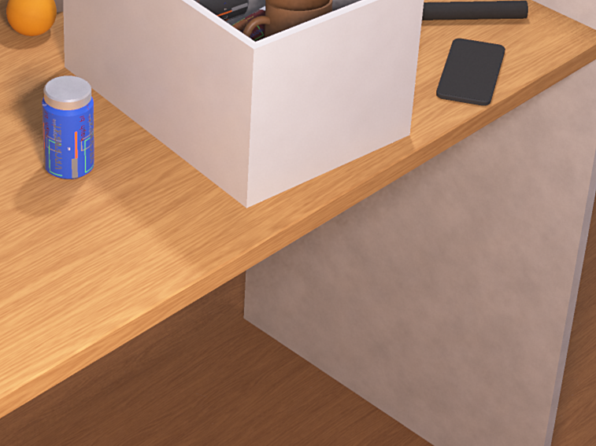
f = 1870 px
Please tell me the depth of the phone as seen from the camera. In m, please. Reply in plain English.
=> The camera is 2.44 m from the phone.
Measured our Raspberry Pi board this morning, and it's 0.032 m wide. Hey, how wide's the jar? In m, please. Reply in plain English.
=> My estimate is 0.06 m.
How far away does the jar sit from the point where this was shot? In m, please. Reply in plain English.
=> Depth: 2.2 m.
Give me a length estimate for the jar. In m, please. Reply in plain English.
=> I make the jar about 0.12 m.
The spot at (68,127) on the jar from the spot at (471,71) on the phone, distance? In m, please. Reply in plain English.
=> My estimate is 0.57 m.
